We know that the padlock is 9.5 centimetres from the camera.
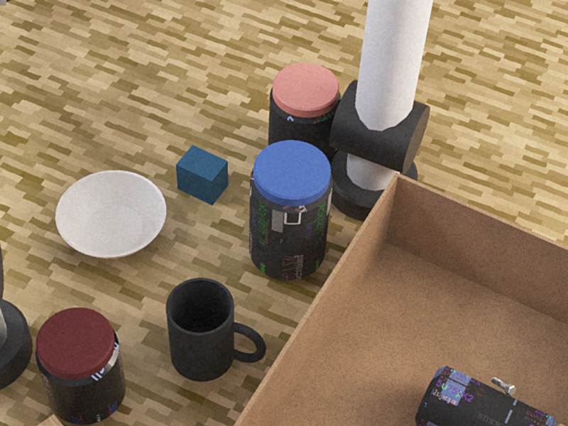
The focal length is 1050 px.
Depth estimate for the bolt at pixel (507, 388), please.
101.6 centimetres
